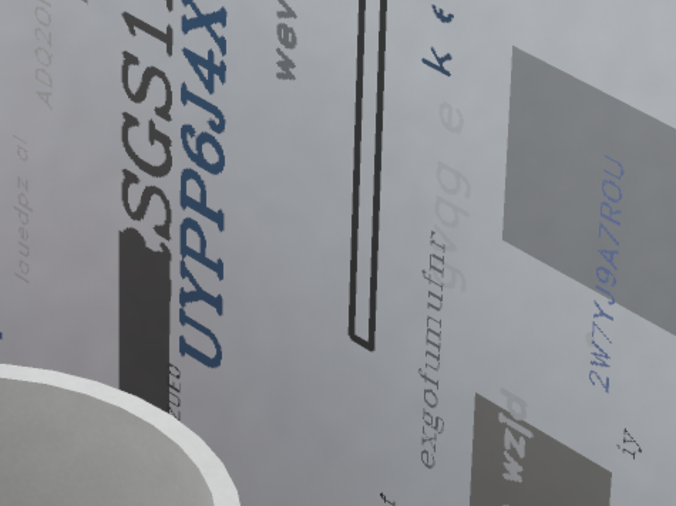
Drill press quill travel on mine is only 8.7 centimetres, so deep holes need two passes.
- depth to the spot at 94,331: 57.1 centimetres
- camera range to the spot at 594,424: 49.8 centimetres
